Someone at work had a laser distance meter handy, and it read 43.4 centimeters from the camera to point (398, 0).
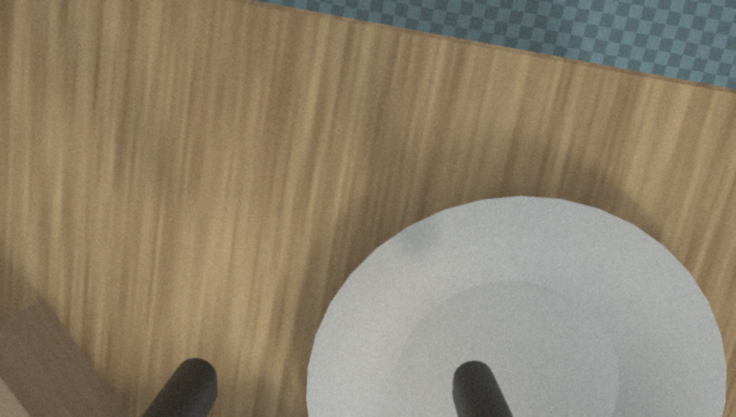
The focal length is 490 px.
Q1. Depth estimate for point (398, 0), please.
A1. 43.4 centimeters

